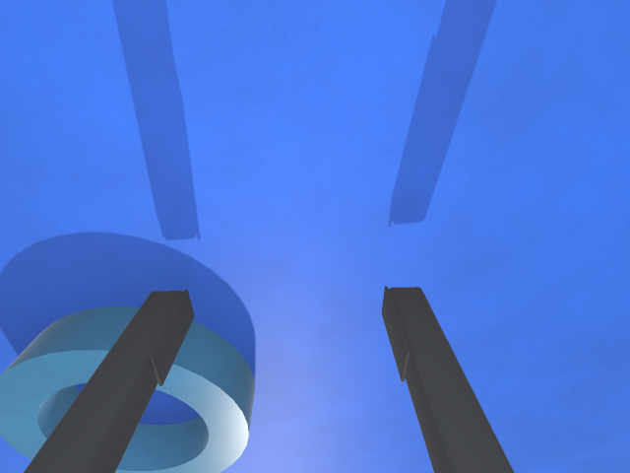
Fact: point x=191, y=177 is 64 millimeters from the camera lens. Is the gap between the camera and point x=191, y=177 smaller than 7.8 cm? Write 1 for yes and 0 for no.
1

